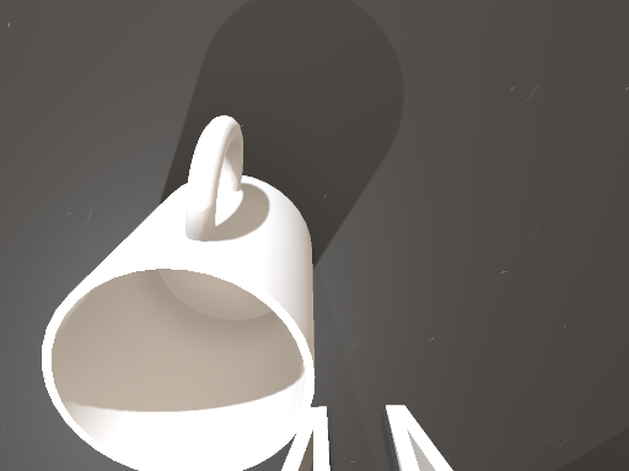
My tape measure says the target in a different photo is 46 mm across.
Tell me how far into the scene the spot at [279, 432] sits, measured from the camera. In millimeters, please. 164
